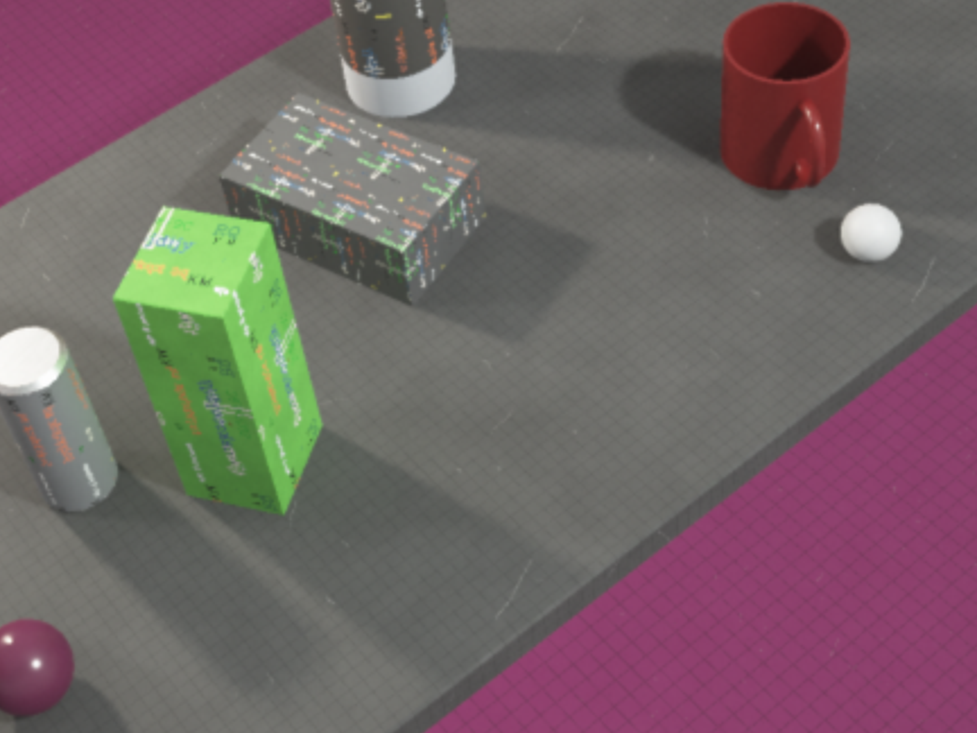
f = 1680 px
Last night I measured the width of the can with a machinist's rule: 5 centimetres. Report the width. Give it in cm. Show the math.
Real span = 5.0 cm (from the question)
No estimate is needed, so the answer is 5.0 cm.
